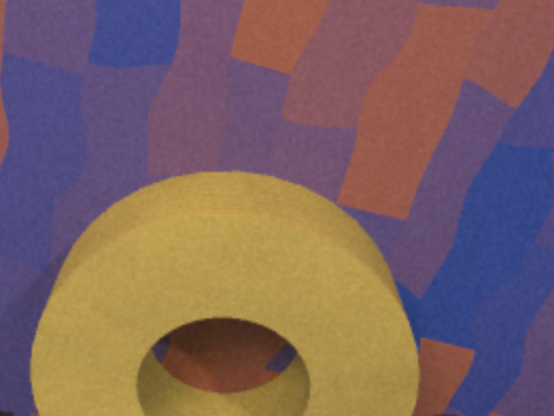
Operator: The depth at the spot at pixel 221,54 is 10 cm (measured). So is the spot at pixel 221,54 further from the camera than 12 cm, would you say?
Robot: no
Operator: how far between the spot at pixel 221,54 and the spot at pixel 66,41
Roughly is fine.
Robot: roughly 2 cm
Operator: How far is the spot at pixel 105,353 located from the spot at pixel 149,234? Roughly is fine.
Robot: roughly 2 cm
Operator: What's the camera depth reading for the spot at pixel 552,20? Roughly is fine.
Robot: roughly 10 cm
